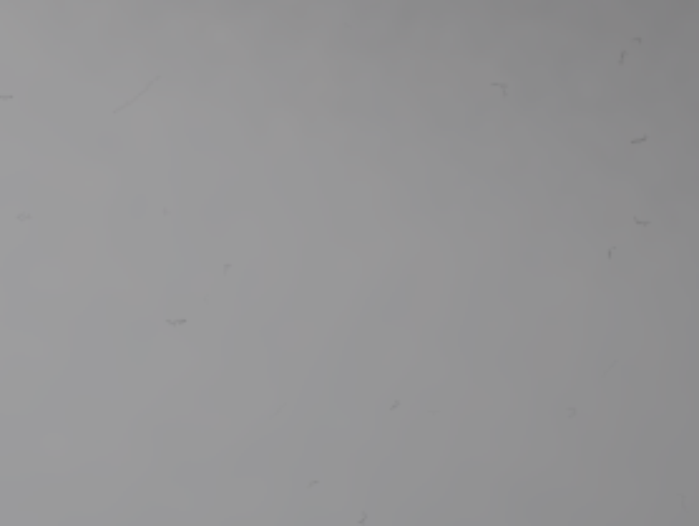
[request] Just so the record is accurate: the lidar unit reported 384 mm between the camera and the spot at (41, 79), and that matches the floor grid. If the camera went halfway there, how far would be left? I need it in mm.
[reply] 192 millimeters
